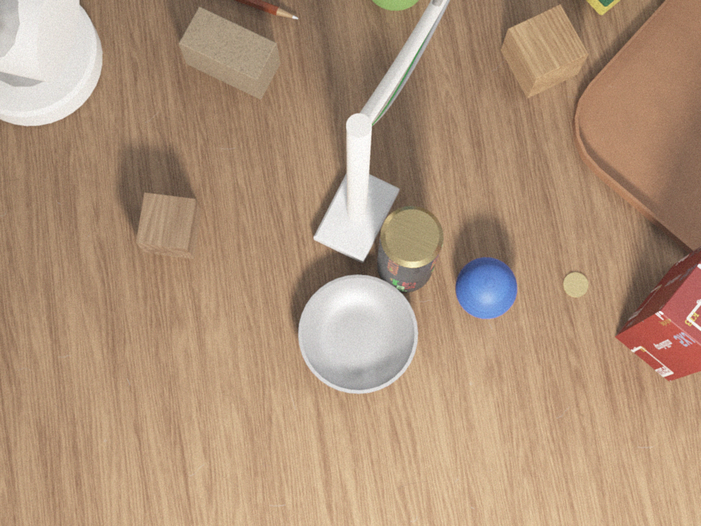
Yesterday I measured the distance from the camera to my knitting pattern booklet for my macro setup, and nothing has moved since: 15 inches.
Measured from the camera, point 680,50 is 44 inches away.
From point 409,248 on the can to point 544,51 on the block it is 10 inches.
